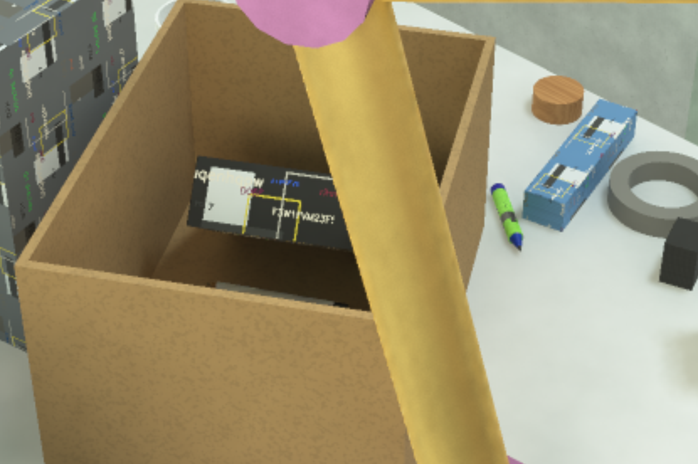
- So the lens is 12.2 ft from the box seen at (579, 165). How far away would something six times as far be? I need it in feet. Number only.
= 73.2
